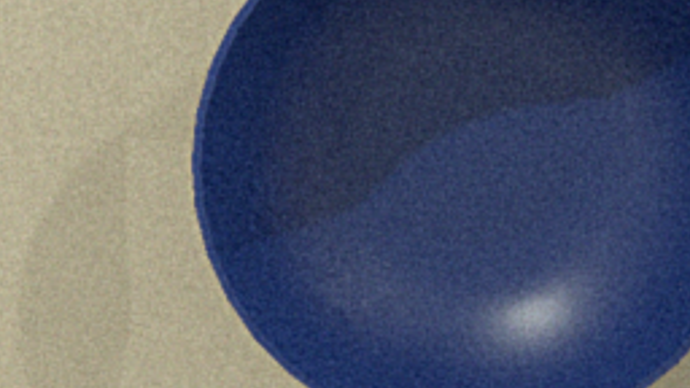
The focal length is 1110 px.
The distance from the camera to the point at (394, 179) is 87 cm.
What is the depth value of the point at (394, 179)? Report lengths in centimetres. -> 87
